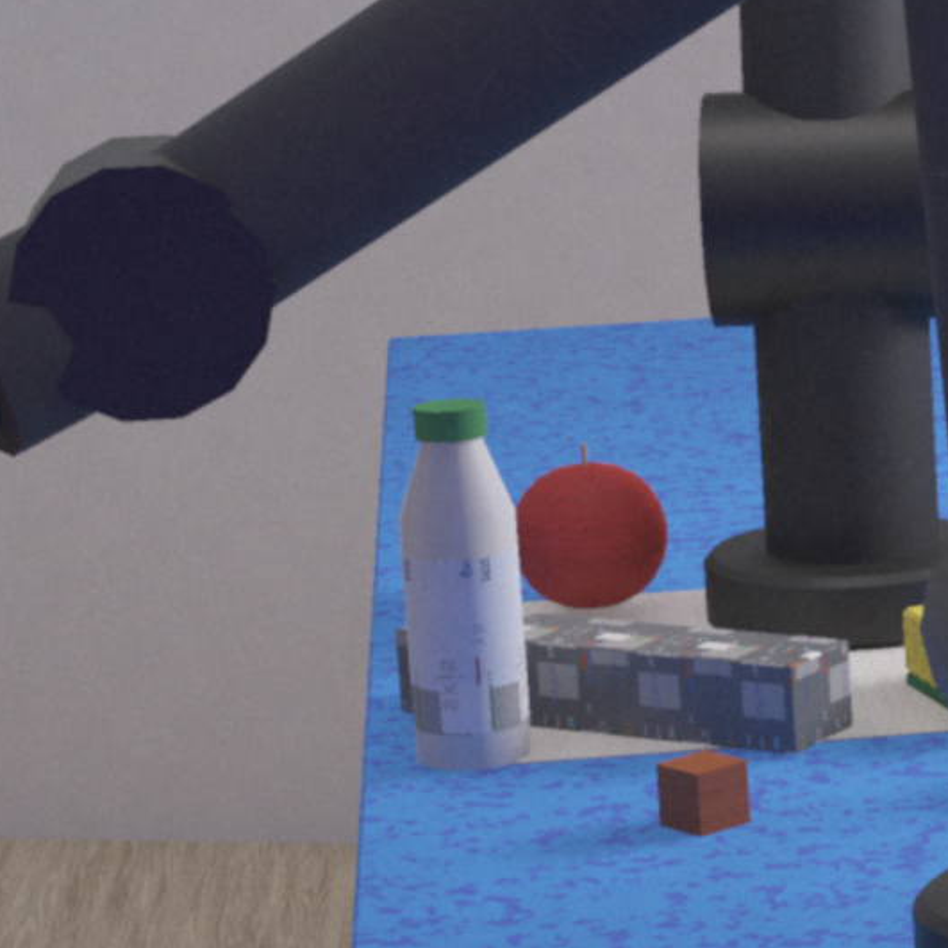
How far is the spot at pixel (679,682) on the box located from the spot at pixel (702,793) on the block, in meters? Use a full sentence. Taking depth into account, the spot at pixel (679,682) on the box and the spot at pixel (702,793) on the block are 0.14 metres apart.
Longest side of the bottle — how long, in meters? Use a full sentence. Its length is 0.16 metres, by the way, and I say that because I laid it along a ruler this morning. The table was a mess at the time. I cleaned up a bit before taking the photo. The span of the bottle along its longest direction is 0.16 metres.
